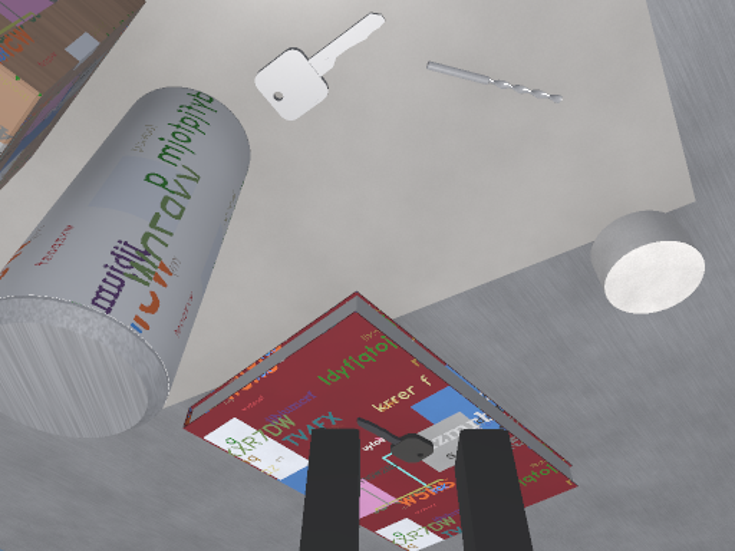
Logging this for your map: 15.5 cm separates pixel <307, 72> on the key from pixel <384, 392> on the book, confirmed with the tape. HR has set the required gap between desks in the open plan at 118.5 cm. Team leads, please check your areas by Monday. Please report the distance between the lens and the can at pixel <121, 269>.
12.9 cm

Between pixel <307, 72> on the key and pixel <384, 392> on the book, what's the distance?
15.5 cm

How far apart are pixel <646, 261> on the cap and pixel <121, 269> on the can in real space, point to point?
18.4 cm

